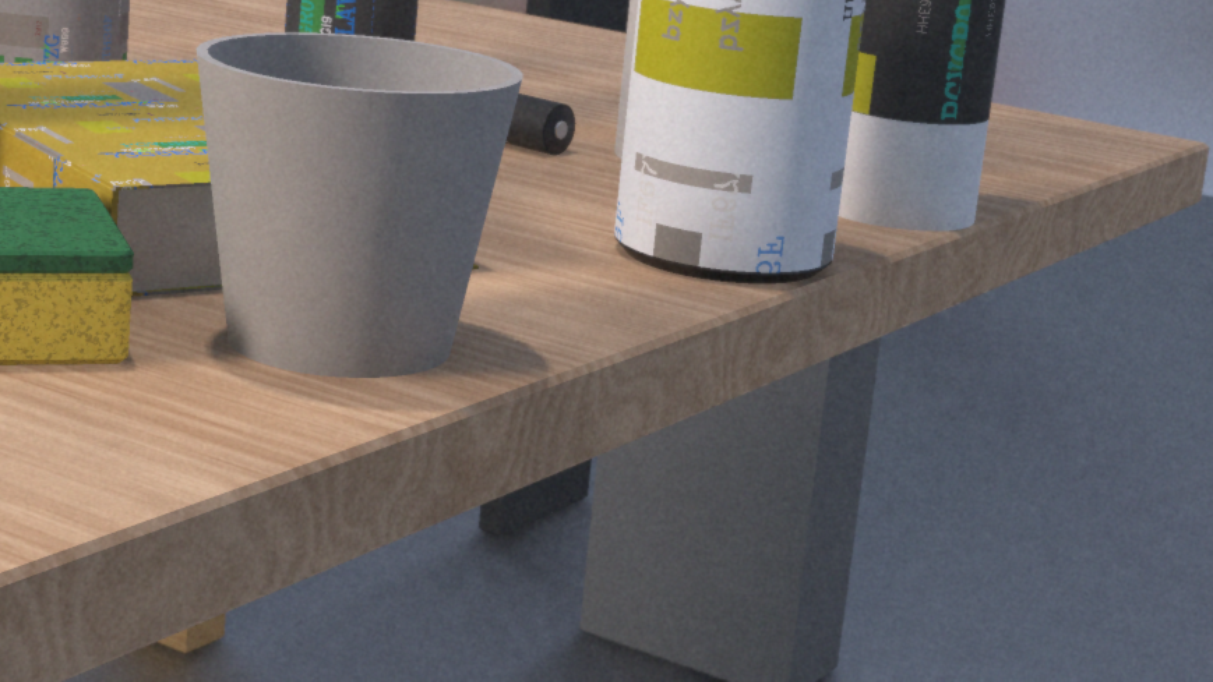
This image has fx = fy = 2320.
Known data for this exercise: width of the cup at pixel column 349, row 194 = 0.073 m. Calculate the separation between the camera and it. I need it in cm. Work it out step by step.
Physical span = 7.3 cm, as given
Edges: (212, 192), (484, 219)
Apparent span = sqrt((484 - 212)**2 + (219 - 192)**2) = 273 px
Distance from the camera = focal length * physical span / apparent span = 2320 * 7.3 / 273 = 62.0 cm
